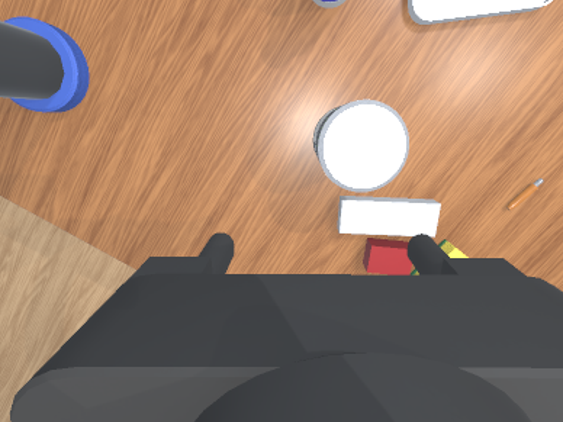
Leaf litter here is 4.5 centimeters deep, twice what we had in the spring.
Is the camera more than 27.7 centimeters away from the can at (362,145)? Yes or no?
No.
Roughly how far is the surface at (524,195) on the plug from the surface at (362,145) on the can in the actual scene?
Roughly 24.8 centimeters.
